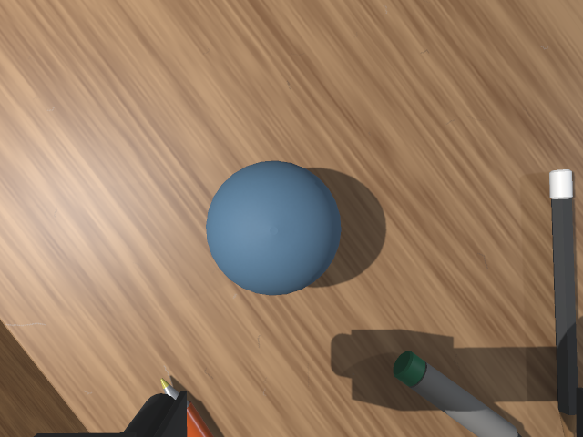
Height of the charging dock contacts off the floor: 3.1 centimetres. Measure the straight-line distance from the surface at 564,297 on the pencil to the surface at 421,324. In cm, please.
7 centimetres
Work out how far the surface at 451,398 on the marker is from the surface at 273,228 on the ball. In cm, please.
12.4 centimetres
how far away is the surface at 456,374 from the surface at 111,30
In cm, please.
24.2 centimetres
